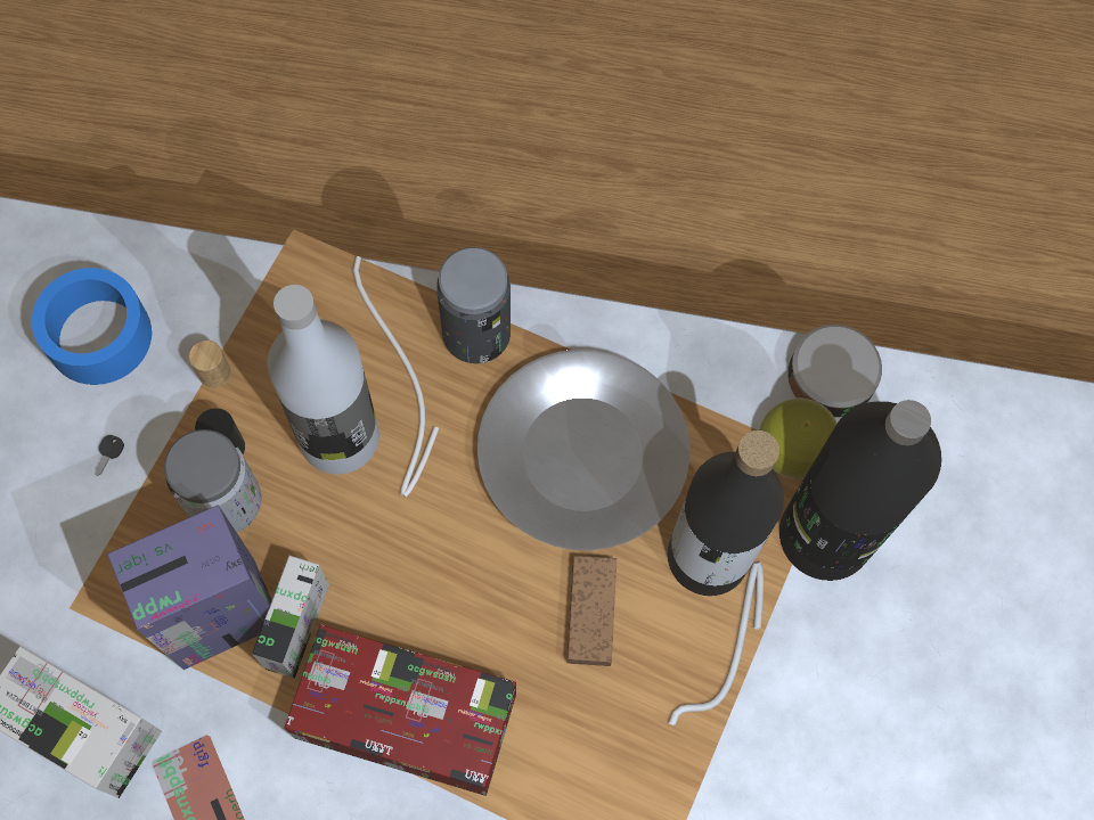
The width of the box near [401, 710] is 0.1 meters.
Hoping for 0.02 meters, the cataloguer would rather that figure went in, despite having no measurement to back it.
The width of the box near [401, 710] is 0.1 meters.
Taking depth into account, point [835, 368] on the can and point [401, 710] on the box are 0.51 meters apart.
